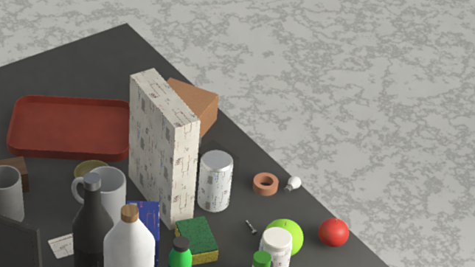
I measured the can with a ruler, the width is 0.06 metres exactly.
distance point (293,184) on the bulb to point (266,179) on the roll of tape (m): 0.06
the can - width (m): 0.06
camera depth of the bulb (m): 2.03
